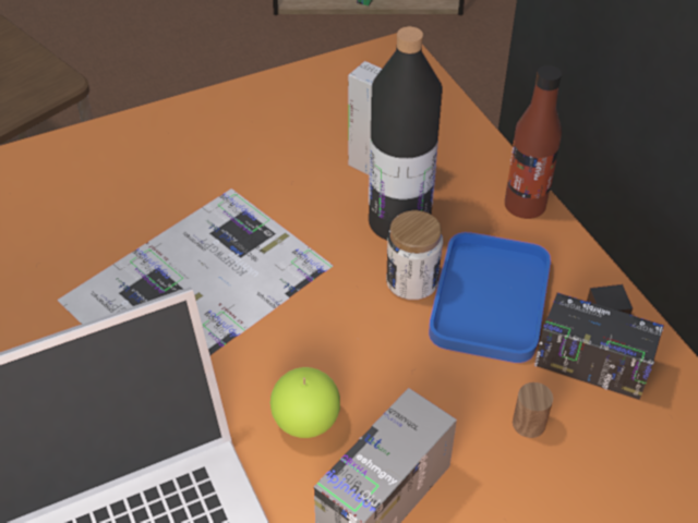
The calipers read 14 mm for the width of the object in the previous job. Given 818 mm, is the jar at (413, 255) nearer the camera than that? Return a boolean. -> False
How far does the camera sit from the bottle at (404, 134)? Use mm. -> 1245 mm.
